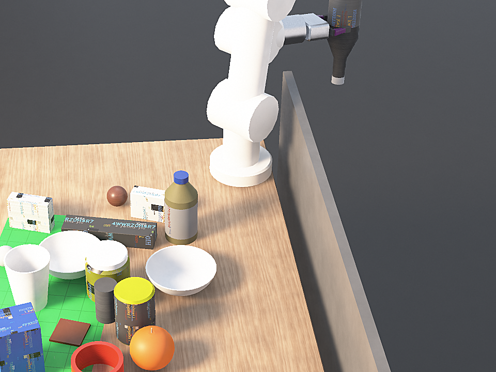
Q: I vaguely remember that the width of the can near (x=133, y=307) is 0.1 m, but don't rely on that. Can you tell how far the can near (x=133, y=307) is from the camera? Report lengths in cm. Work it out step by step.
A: Physical size ≈ 7.2 cm
Opposite edges: (114, 311), (155, 310)
Size in the image = √((155 - 114)² + (311 - 310)²) = 41 px
Focal length ≈ 1110 px
Depth = focal length · physical size / size in the image = 1110 · 7.2 / 41 = 194.9 cm
